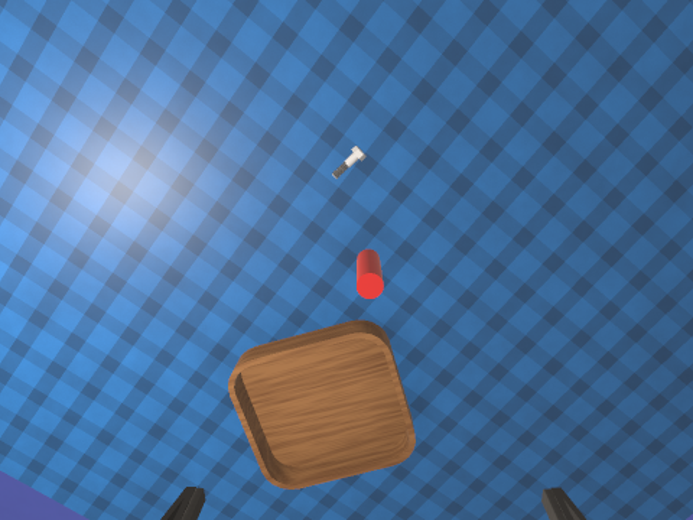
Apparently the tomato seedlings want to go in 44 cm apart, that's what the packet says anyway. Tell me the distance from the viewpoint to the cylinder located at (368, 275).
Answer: 38.3 cm, roughly.
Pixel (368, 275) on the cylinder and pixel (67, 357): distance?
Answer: Straight line: 35.2 cm.
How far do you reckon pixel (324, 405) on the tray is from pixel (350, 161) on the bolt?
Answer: Around 26.7 cm.
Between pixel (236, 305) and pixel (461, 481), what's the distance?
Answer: About 33.5 cm apart.
